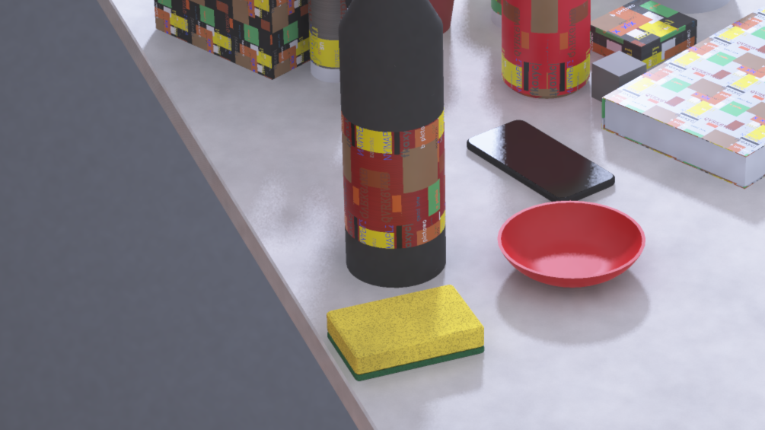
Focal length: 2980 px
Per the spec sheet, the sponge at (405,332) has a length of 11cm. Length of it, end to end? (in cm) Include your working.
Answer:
Actual span = 11.0 cm (given)
No estimate is needed, so the answer is 11.0 cm.
